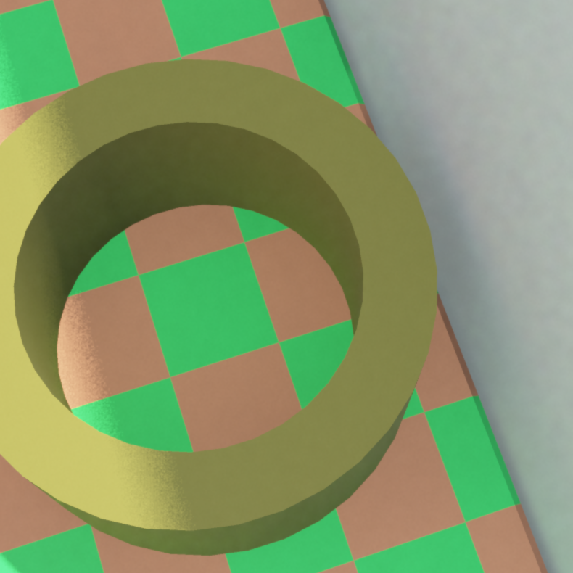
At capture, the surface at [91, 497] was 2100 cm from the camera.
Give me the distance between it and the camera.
I think there's been a mix-up: it looks like 24 cm, not 2100 cm.
